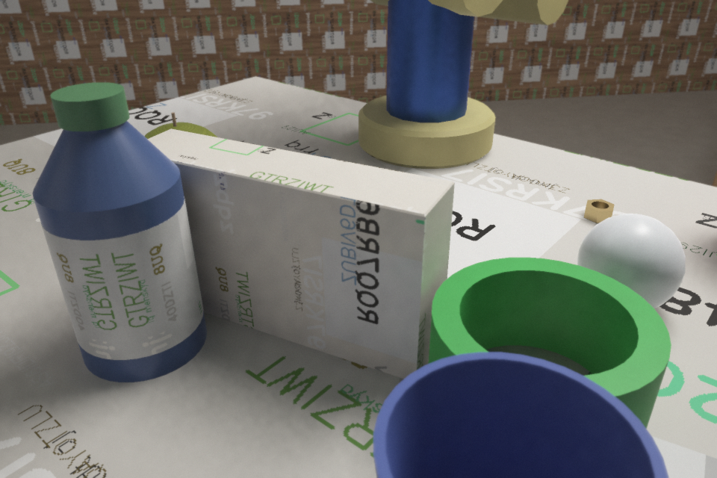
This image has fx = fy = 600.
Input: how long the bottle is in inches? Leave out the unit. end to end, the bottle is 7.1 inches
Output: 7.1
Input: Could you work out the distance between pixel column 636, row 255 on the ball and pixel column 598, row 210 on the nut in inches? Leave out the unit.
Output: 6.4
